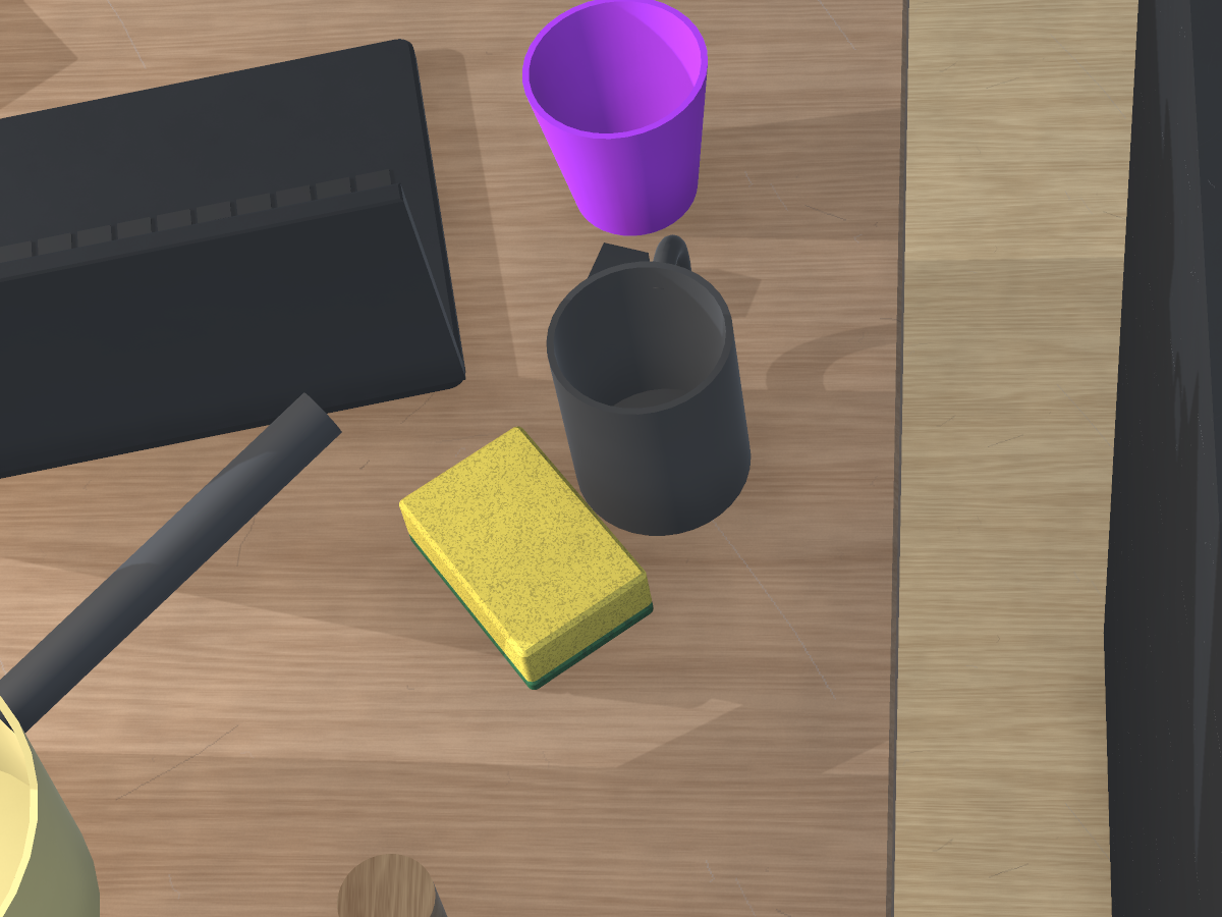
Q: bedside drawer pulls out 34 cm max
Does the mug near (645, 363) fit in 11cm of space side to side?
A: Yes.
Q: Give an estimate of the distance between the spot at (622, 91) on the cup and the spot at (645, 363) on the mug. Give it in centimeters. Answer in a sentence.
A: Measured point to point, the spot at (622, 91) on the cup and the spot at (645, 363) on the mug are 14.9cm apart.
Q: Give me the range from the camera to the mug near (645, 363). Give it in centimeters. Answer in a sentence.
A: Relative to the camera, the mug near (645, 363) sits at a depth of 121cm.
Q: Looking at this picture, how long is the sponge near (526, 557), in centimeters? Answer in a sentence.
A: The longest visible dimension of the sponge near (526, 557) is 10cm.
